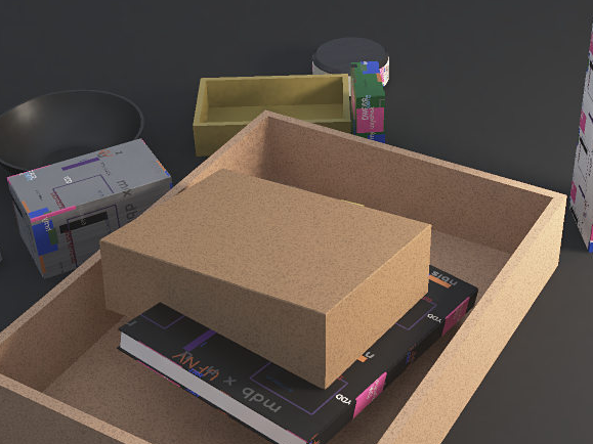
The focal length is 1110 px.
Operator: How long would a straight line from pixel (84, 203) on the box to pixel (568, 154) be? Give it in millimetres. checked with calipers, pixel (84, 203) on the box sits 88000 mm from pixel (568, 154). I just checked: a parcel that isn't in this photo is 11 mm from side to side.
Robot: I think there's been a mix-up: it looks like 483 mm, not 88000 mm.
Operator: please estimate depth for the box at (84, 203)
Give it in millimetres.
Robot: 960 mm
